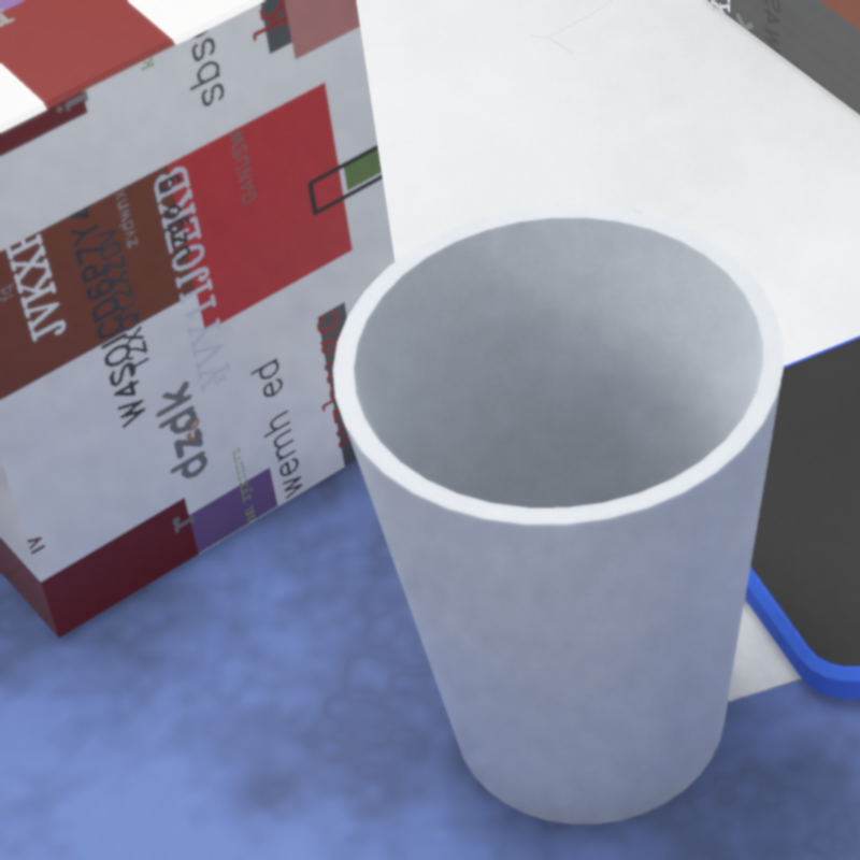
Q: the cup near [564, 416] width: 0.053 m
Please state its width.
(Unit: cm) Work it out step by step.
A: Actual size ≈ 5.3 cm (from the question)
No estimate is needed, so the answer is 5.3 cm.
